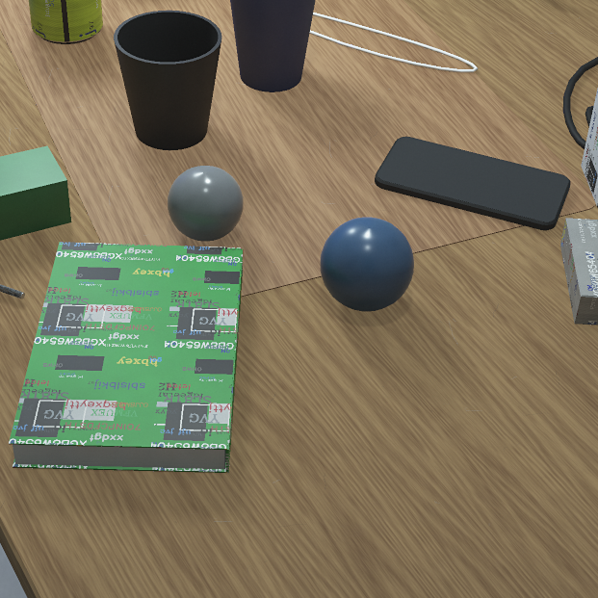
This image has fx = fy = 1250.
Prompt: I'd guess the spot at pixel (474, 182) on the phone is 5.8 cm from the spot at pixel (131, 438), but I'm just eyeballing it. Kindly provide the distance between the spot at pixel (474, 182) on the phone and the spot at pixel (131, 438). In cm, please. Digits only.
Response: 38.3

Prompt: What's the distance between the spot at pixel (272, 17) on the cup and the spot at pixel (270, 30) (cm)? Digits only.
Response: 1.3

